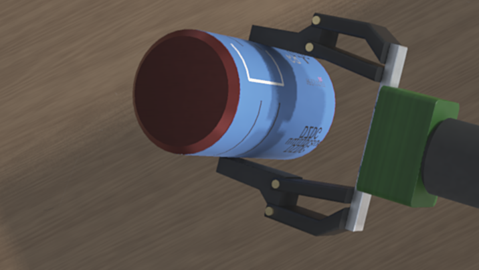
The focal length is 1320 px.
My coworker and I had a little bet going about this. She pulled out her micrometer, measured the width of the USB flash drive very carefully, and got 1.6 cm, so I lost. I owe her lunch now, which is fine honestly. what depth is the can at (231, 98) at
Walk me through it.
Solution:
Actual size ~ 6.3 cm
Edge pixels: (229, 156), (238, 38)
Apparent size = sqrt((238 - 229)**2 + (156 - 38)**2) = 118 px
Distance from the camera = focal length * actual size / apparent size = 1320 * 6.3 / 118 = 70.5 cm
